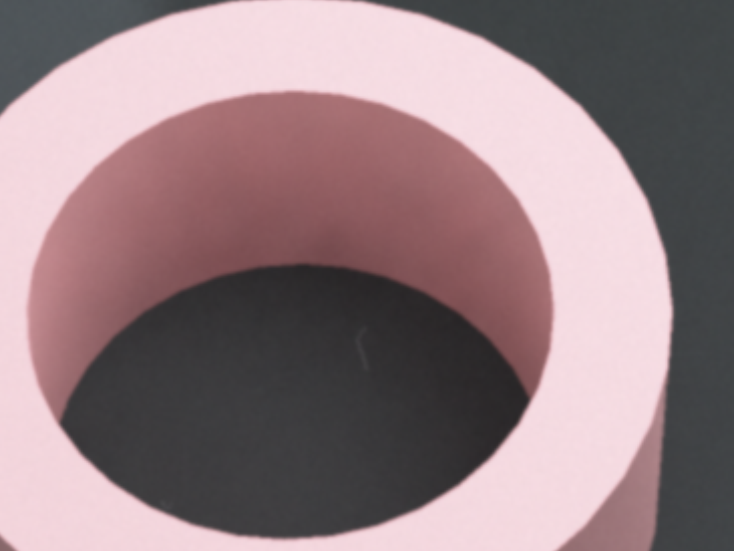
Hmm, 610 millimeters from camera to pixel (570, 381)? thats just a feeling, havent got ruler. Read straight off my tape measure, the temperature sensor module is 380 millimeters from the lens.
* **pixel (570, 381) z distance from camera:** 702 millimeters.
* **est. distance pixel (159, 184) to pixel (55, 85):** 23 millimeters.
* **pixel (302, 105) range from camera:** 732 millimeters.
